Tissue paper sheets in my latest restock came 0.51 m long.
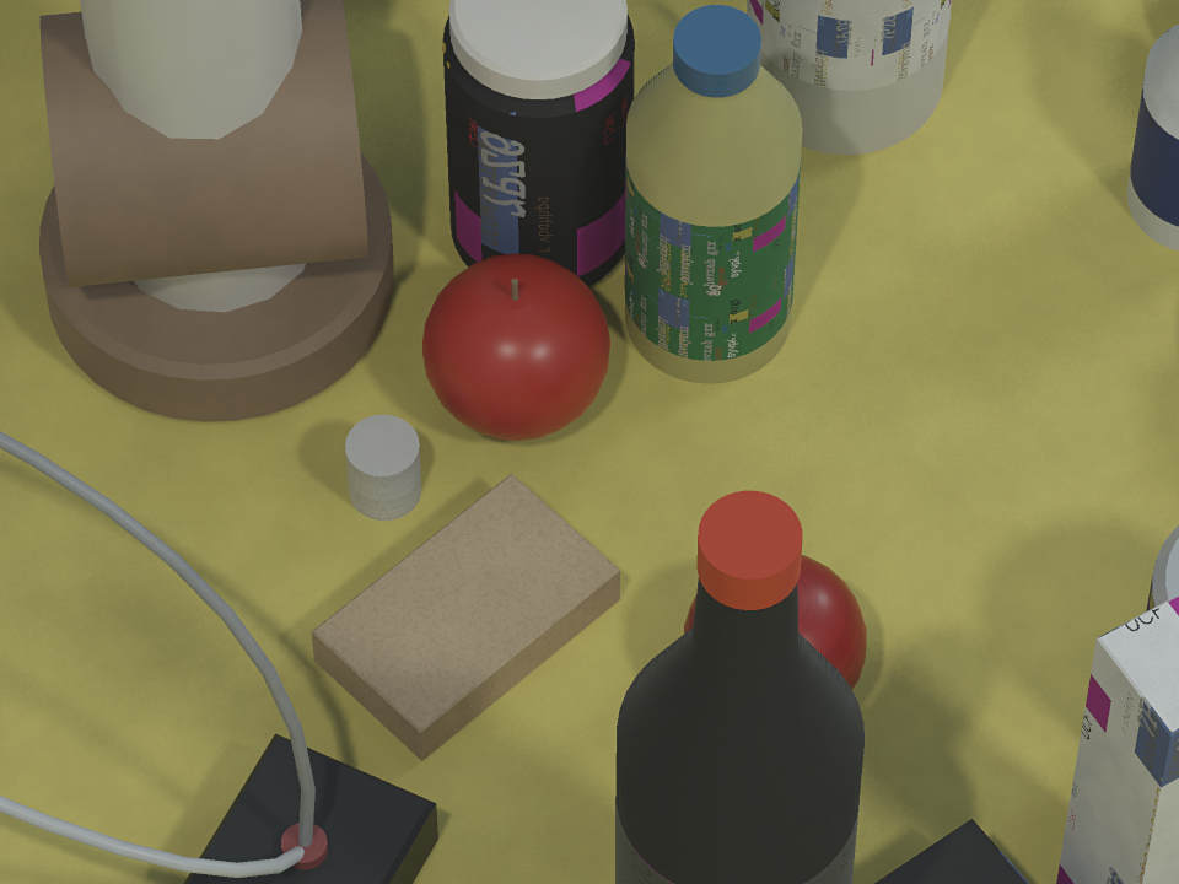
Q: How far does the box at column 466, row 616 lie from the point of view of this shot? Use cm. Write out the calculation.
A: Physical span: about 9.8 cm
Edge pixels: (360, 701), (572, 528)
Apparent span = sqrt((572 - 360)^2 + (701 - 528)^2) = 274 px
Focal length: about 4970 px
Depth = focal length * physical span / apparent span = 4970 * 9.8 / 274 = 177.8 cm
